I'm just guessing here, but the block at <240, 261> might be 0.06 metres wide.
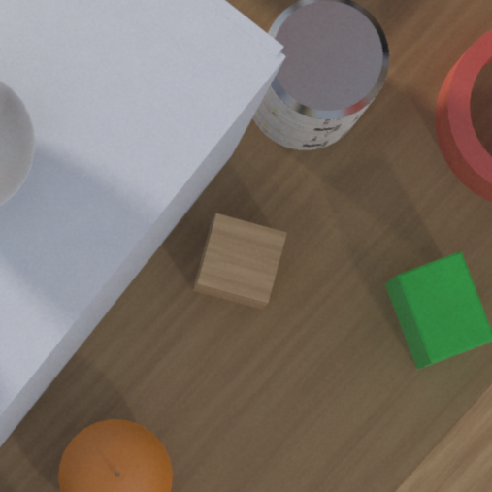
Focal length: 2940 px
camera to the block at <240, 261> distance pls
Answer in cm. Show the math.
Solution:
Real size ≈ 4.1 cm
Edge pixels: (203, 251), (276, 271)
Size in the image = √((276 - 203)² + (271 - 251)²) = 76 px
Depth = focal length × real size / size in the image = 2940 × 4.1 / 76 = 158.6 cm
